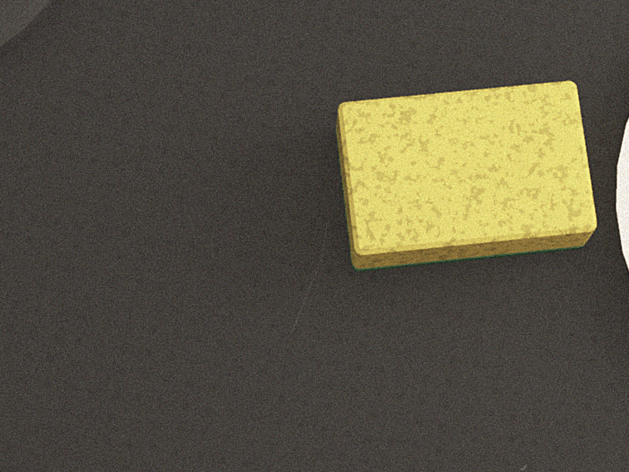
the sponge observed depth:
87.6 cm
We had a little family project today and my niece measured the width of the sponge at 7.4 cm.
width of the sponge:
7.4 cm
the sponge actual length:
10.7 cm
